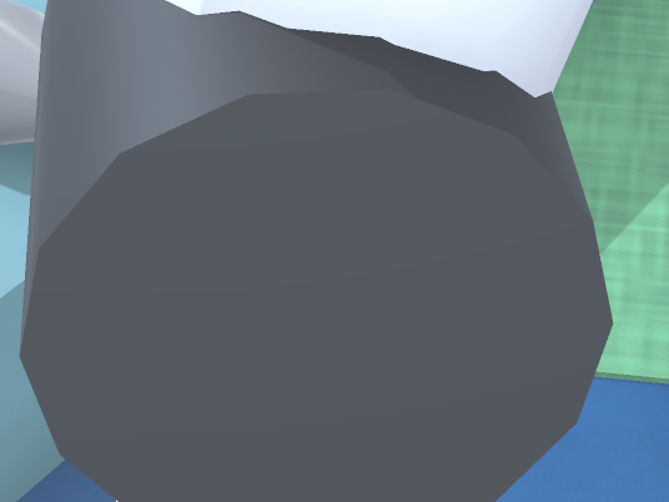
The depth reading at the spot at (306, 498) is 0.41 m.
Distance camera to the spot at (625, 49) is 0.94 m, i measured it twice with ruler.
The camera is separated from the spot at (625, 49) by 0.94 m.
